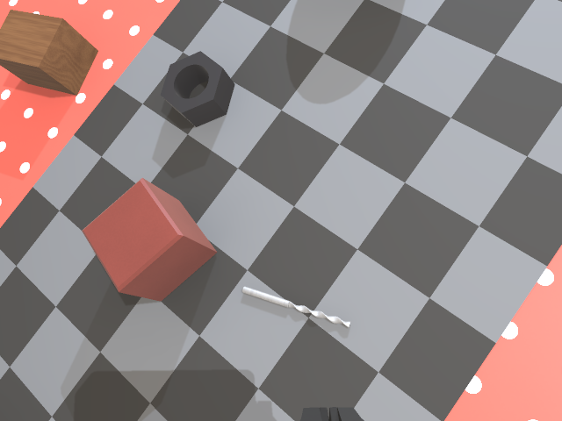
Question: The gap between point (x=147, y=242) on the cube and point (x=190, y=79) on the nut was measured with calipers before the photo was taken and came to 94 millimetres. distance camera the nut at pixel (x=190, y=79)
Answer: 247 millimetres

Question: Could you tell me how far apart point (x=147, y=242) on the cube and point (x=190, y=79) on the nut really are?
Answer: 94 millimetres

